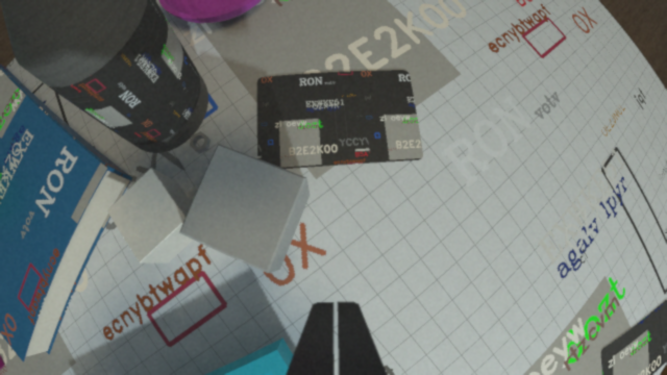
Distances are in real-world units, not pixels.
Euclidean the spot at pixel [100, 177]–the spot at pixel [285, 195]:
9.7 cm
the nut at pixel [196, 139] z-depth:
17.1 cm
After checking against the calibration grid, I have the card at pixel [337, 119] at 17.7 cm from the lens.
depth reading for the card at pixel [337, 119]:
17.7 cm
